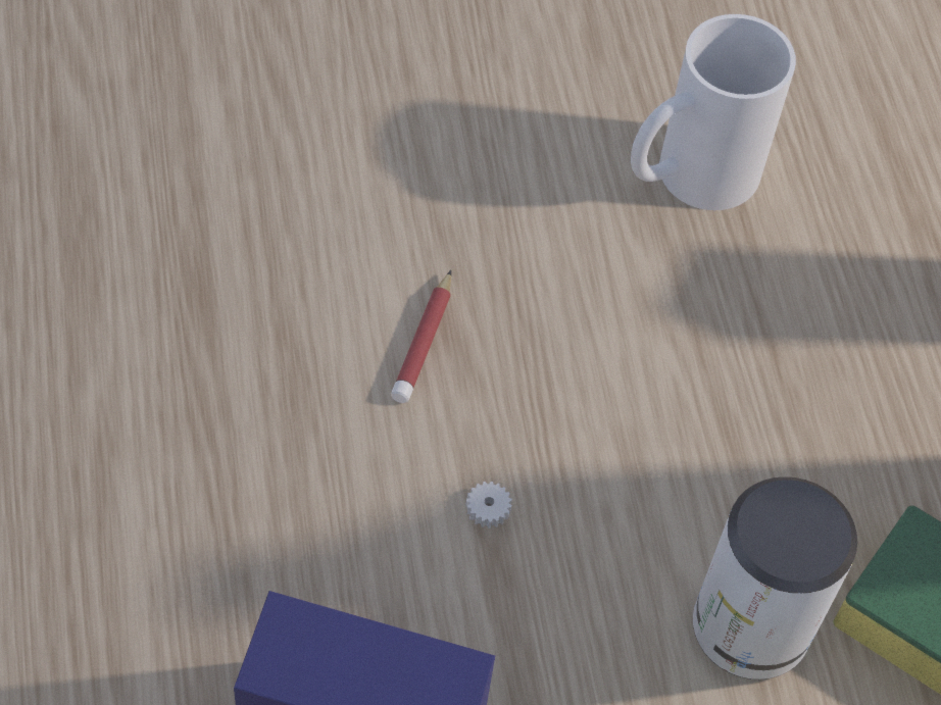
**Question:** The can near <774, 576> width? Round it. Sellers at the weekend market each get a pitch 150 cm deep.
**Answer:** Approximately 6 cm.

